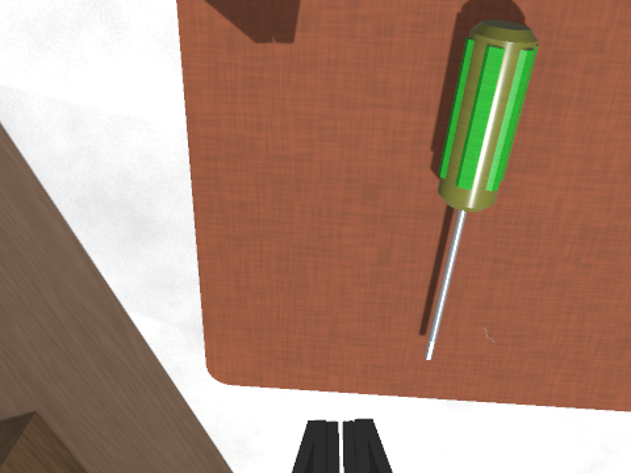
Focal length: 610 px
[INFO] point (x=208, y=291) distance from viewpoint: 26 cm
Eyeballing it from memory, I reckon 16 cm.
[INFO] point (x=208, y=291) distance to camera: 26 cm
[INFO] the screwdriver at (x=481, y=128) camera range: 19.3 cm
